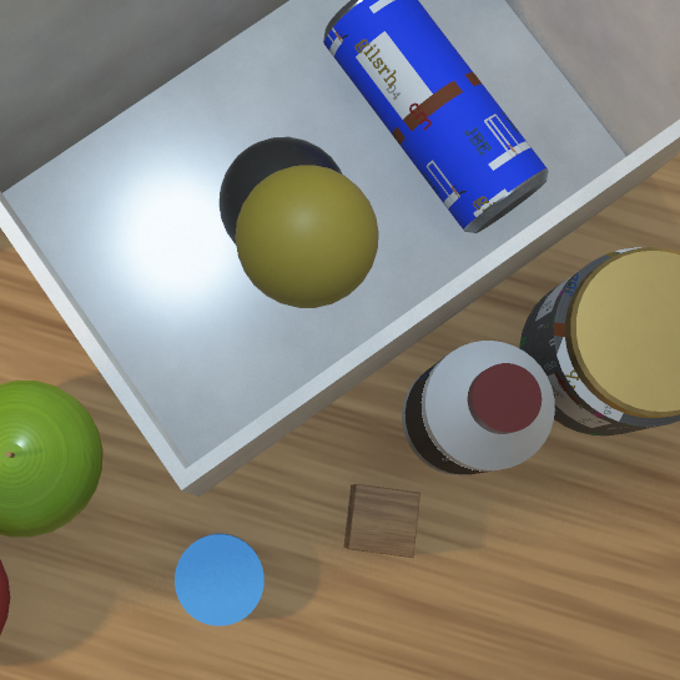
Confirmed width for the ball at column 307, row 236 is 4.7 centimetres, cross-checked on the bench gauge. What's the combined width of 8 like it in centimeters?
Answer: 37.6 centimetres
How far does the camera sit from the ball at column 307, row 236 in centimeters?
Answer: approximately 42.7 centimetres
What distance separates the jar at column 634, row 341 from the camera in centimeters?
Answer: approximately 43.9 centimetres
